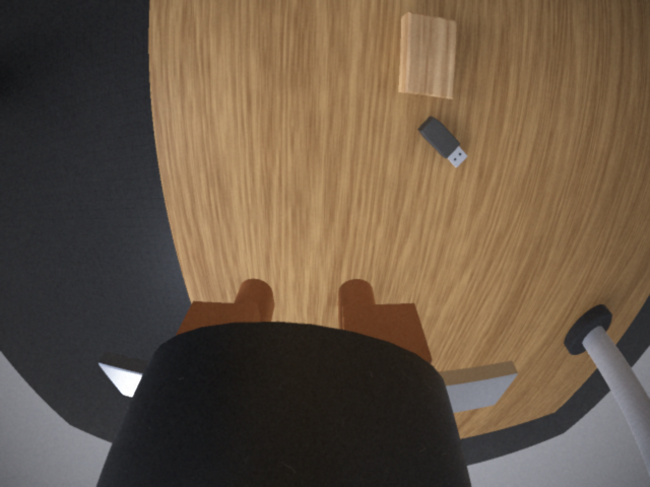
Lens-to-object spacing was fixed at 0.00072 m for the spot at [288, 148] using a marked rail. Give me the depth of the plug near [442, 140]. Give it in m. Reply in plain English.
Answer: Approximately 0.174 m.
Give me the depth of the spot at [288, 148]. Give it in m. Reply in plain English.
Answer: 0.00072 m can't be right. It looks like about 0.188 m.
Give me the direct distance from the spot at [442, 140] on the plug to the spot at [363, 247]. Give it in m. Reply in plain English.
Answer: I'd say 0.101 m.
